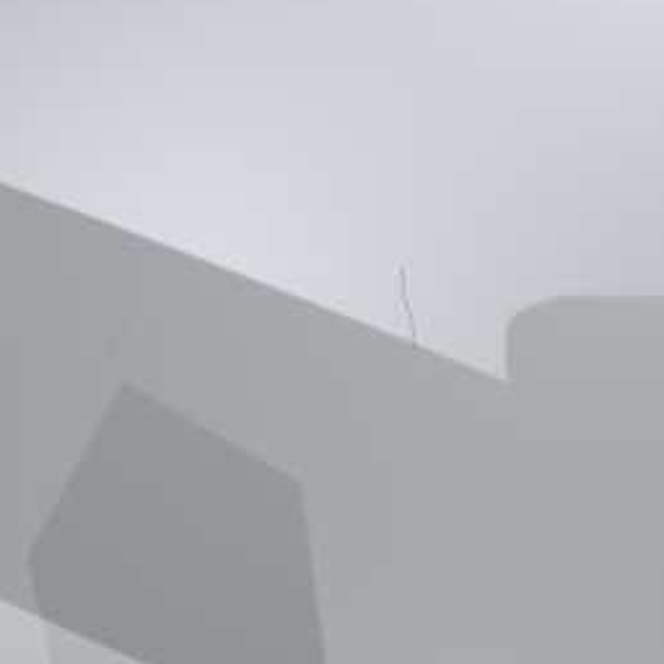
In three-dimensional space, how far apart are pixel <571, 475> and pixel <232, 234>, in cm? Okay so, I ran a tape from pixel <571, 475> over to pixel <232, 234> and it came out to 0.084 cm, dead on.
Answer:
It looks closer to 11.2 cm, so I'd double-check that 0.084 cm.
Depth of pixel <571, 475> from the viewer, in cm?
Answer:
28.8 cm.
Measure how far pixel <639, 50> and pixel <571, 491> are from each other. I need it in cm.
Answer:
11.6 cm.
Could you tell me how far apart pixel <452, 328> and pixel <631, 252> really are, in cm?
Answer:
5.1 cm.
